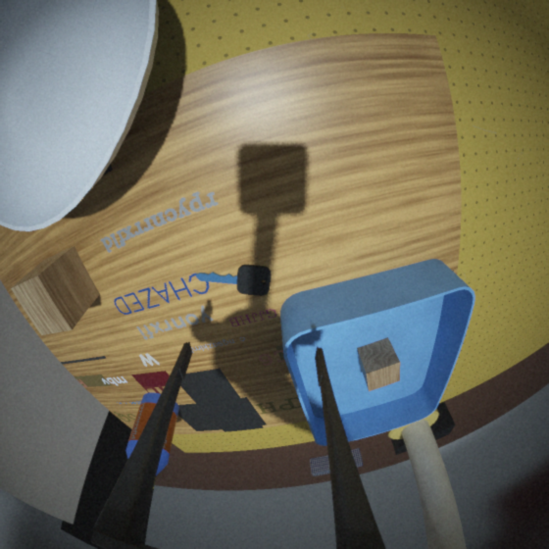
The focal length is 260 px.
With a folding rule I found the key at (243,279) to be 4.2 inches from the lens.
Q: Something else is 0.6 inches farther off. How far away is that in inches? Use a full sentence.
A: That comes to 4.8 inches.
